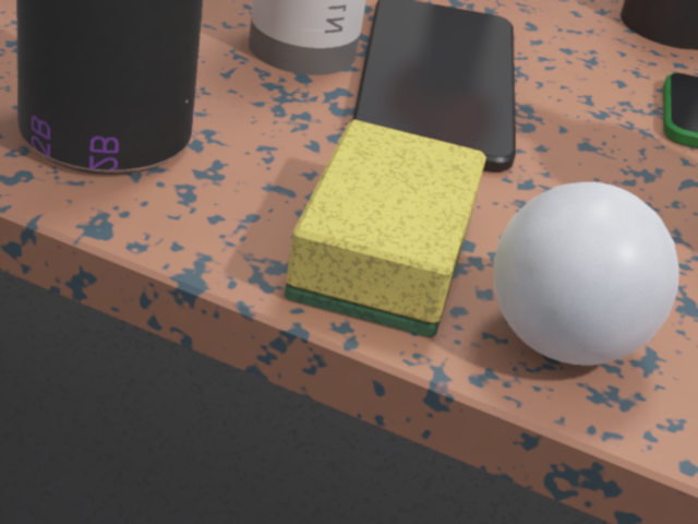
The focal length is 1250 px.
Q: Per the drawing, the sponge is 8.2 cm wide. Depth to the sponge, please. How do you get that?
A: Physical size = 8.2 cm (as stated)
Endpoints: (306, 204), (461, 246)
Apparent size = sqrt((461 - 306)^2 + (246 - 204)^2) = 161 px
Distance from the camera = focal length * physical size / apparent size = 1250 * 8.2 / 161 = 63.7 cm
